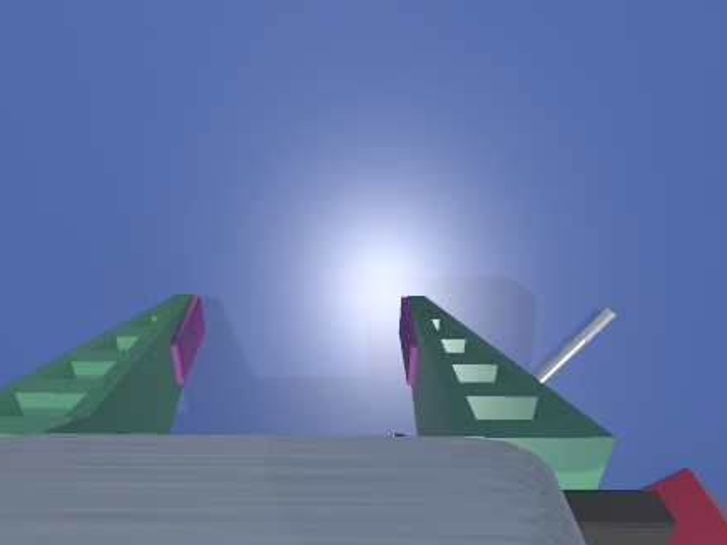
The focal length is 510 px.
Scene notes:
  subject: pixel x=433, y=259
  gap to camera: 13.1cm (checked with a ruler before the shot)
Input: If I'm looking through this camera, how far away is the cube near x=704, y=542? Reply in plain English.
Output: It's 15.6cm away.
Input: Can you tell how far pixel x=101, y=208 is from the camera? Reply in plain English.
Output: Depth: 12.1cm.
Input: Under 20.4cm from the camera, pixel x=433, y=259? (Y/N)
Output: Y
